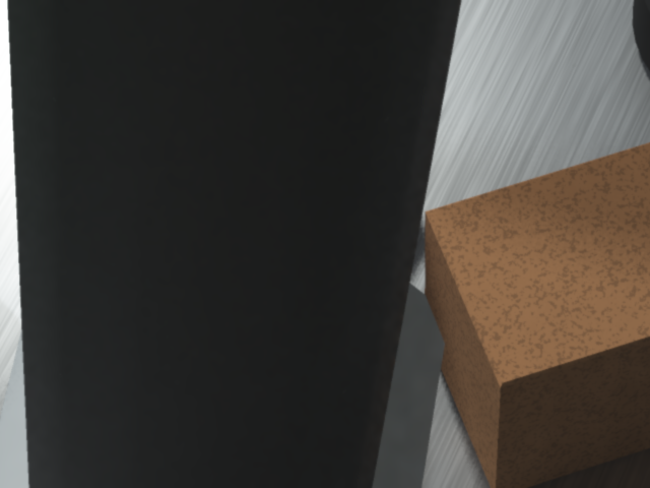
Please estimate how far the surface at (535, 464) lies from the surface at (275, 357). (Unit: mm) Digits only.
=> 289
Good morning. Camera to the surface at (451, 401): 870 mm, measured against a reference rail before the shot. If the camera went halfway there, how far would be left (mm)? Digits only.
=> 435
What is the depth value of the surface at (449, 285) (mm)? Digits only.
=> 823
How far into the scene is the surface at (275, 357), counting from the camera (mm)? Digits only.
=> 565
